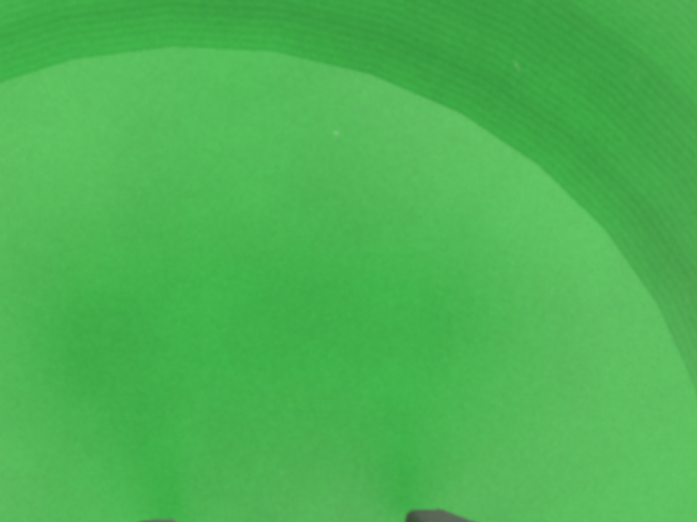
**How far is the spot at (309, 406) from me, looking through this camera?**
About 14.4 cm.

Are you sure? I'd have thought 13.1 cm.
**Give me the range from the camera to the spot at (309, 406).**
That's 14.4 cm.

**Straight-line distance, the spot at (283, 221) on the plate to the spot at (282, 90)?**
About 1.7 cm, straight-line.

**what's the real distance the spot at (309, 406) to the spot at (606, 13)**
Around 6.5 cm, point to point.

